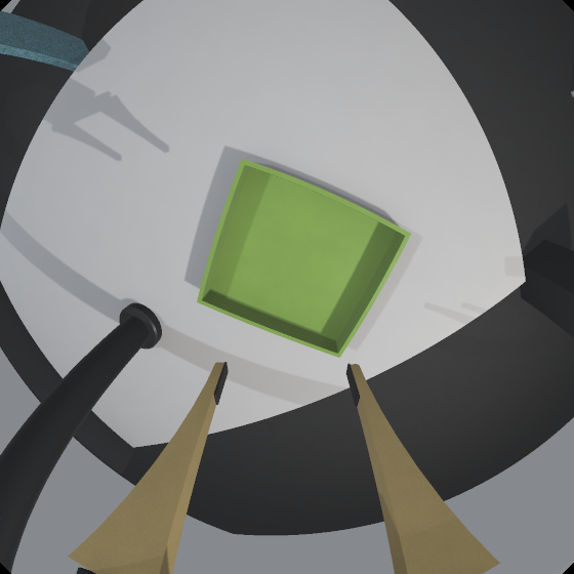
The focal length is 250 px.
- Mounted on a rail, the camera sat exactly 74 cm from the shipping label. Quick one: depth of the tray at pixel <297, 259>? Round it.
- About 34 cm
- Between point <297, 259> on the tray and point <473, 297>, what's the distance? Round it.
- About 31 cm
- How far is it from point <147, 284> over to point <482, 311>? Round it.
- About 59 cm
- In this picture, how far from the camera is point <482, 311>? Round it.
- About 34 cm
